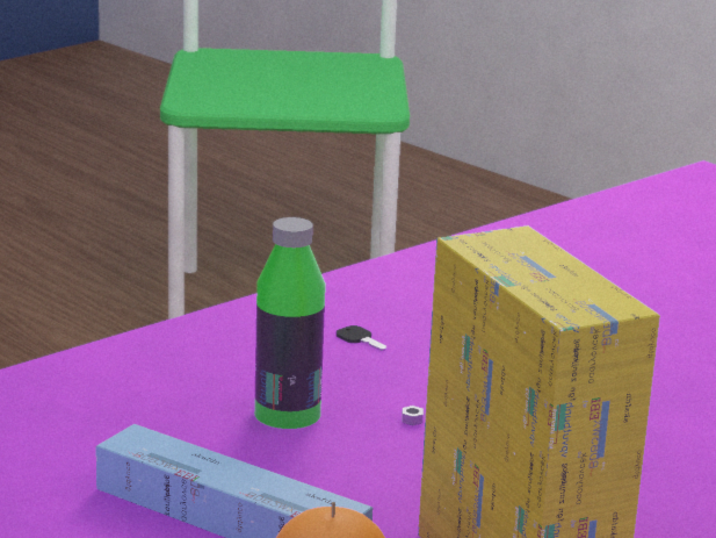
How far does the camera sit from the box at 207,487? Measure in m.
1.275
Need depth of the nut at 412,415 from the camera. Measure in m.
1.449
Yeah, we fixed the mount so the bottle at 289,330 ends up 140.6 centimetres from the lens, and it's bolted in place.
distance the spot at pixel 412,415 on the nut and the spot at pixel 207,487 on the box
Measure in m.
0.231
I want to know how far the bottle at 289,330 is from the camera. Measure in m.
1.406
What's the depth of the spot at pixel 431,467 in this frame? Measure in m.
1.261
